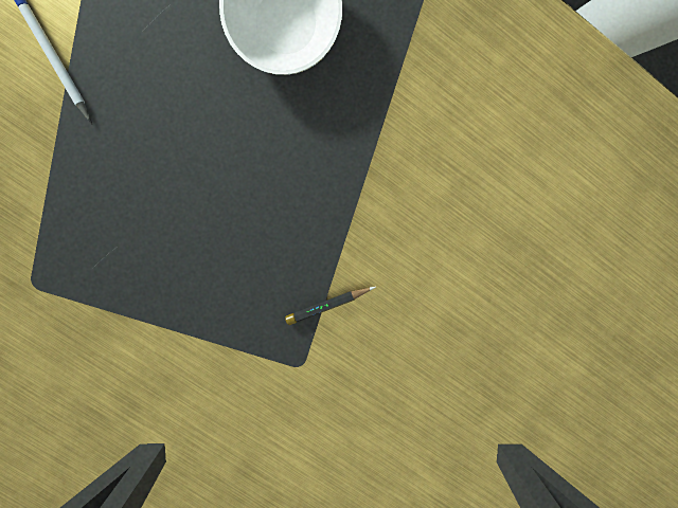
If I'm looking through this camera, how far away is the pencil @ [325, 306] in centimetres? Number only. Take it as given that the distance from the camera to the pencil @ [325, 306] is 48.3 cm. 48.3
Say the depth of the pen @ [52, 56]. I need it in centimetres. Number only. 43.6
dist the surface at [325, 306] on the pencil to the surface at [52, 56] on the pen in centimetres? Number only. 38.8
